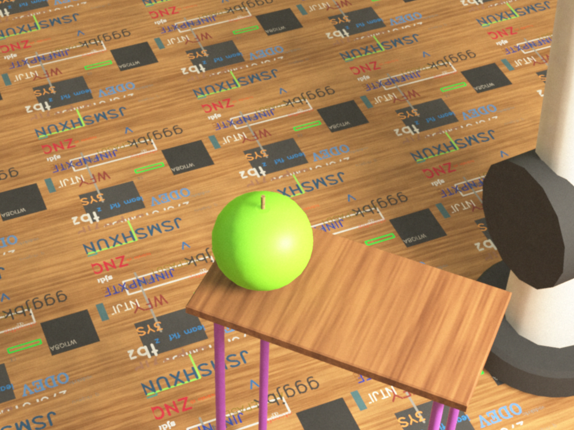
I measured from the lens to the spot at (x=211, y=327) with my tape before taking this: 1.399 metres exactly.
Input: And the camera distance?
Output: 1.399 metres
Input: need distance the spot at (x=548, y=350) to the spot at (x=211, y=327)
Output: 0.373 metres
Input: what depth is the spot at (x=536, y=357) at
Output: 1.327 metres
